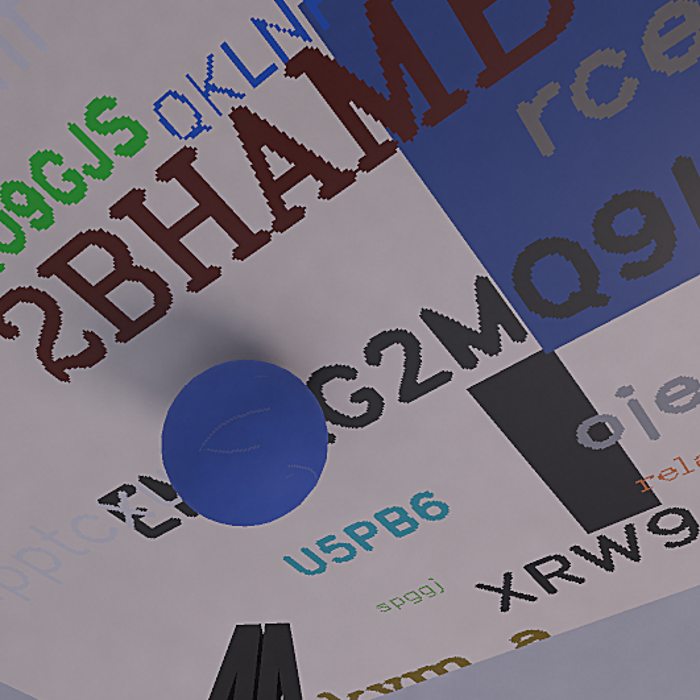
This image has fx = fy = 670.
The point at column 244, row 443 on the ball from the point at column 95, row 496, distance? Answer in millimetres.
87

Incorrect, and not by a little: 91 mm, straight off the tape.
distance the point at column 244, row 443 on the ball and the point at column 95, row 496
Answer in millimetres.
91

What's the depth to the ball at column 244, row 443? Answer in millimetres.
150

